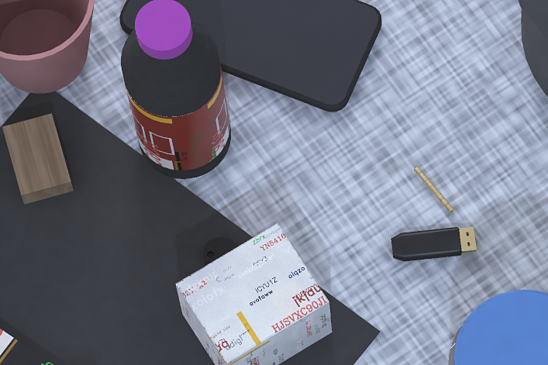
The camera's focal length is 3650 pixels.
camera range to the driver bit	6.9 feet
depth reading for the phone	7 feet
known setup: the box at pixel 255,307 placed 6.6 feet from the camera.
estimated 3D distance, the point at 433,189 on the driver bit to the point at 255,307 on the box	0.5 feet
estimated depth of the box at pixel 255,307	6.6 feet
